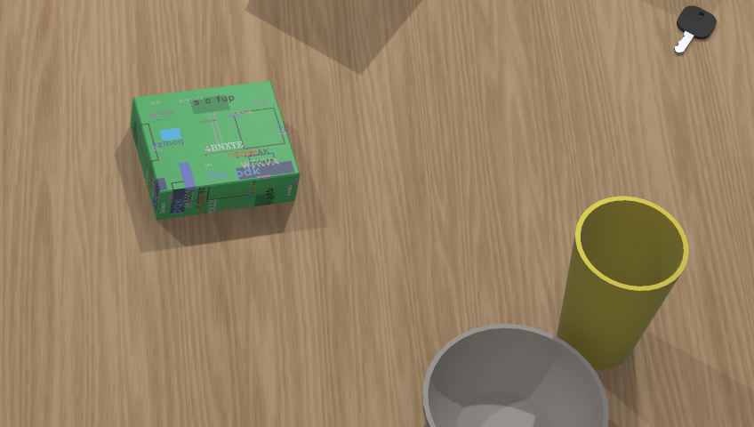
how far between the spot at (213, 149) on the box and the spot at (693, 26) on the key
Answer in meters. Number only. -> 0.36
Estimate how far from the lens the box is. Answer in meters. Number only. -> 1.53
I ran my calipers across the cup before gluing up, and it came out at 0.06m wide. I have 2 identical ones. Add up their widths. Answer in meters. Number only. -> 0.12
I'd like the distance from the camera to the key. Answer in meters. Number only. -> 1.65
